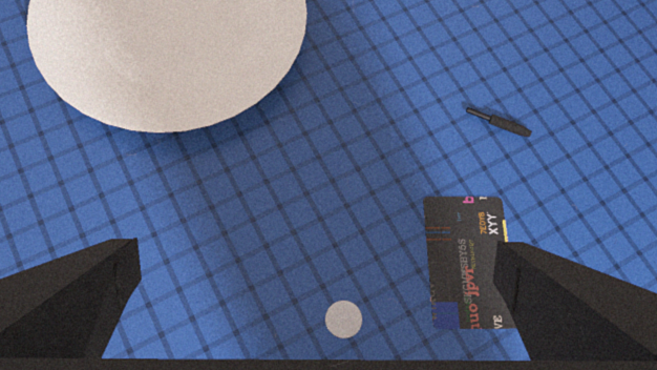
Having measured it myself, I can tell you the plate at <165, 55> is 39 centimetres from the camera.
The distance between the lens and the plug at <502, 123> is 39 centimetres.
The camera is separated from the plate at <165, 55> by 39 centimetres.
